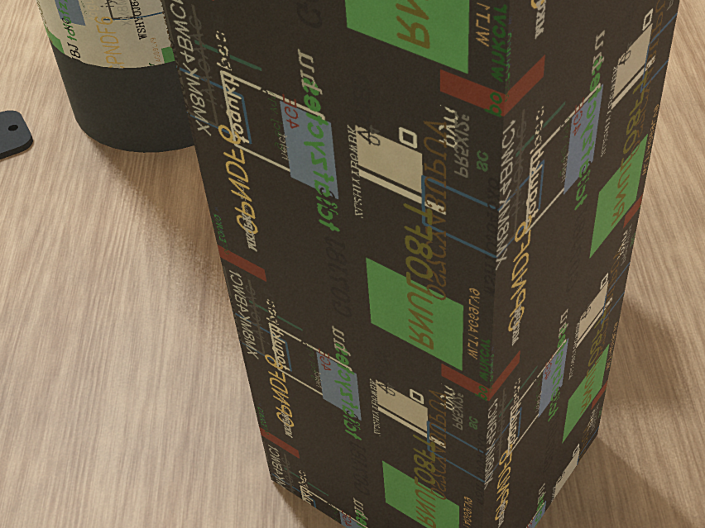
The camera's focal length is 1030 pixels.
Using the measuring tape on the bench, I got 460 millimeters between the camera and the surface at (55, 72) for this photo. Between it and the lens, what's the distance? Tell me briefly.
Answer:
That's 460 millimeters.
